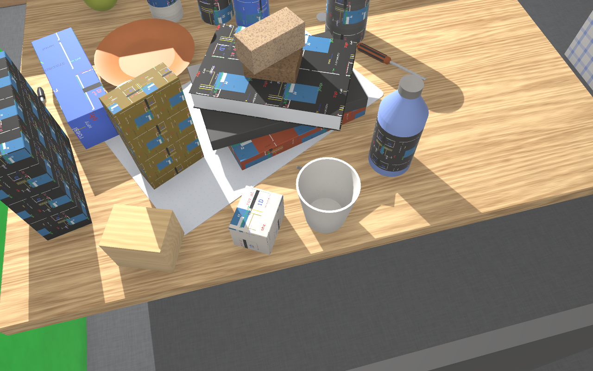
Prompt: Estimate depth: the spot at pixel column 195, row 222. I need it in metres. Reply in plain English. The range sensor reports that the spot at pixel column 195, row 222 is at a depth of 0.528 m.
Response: I'll go with the given 0.528 m.

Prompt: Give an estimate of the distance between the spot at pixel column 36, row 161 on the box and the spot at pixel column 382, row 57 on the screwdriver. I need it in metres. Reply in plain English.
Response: I get 0.462 m.

